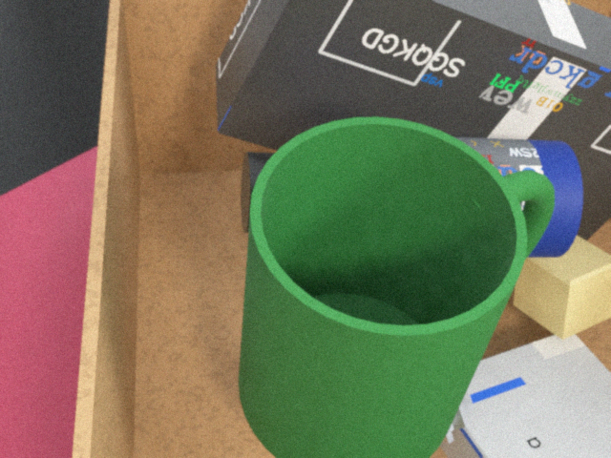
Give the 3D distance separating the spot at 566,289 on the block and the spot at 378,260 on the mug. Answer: 9.5 cm
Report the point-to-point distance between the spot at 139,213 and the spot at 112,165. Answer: 15.3 cm
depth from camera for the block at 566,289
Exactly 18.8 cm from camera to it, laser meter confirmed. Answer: 18.8 cm
